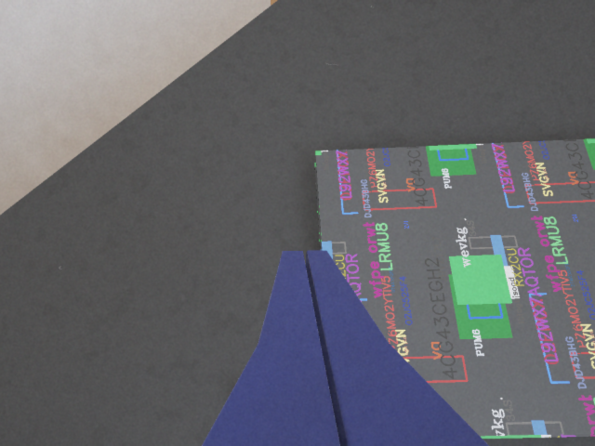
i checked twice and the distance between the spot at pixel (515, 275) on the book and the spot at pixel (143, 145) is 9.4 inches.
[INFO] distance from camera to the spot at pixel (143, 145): 11.1 inches
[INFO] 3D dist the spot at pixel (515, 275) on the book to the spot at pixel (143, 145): 9.4 inches
